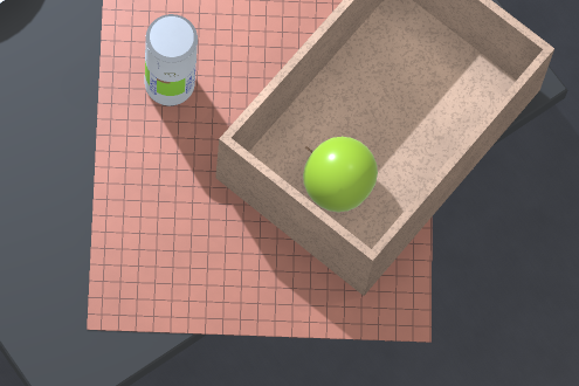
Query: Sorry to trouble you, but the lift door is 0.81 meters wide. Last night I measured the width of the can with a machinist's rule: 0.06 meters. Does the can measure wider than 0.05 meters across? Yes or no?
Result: yes
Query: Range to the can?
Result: about 3.68 meters
